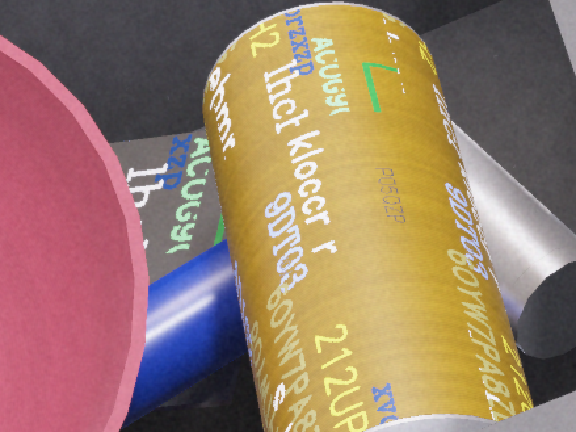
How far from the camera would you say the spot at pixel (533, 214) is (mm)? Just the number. 655
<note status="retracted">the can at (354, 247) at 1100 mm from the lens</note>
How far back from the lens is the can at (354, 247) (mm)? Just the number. 581
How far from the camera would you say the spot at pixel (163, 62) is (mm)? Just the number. 758
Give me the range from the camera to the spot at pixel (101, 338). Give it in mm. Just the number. 619
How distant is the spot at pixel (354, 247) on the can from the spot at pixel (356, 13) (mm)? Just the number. 75
